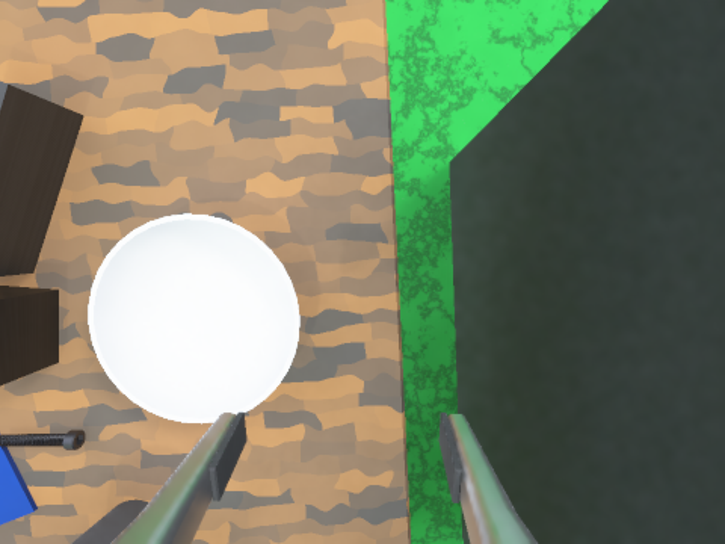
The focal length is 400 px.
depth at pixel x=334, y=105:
0.251 m
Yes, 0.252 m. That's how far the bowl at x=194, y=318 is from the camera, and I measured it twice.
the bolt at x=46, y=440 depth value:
0.257 m
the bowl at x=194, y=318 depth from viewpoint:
0.252 m
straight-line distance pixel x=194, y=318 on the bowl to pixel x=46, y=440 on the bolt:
0.122 m
